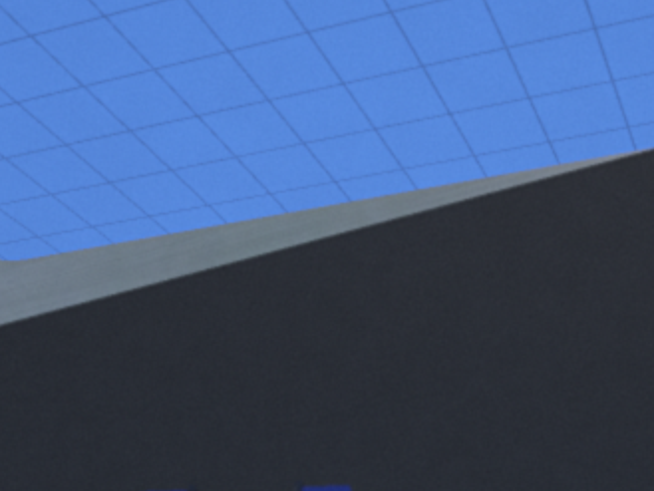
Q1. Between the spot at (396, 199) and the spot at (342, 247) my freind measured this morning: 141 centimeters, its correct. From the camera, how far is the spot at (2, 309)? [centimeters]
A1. 26.2 cm

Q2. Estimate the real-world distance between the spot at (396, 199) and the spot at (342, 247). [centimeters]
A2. 141 cm

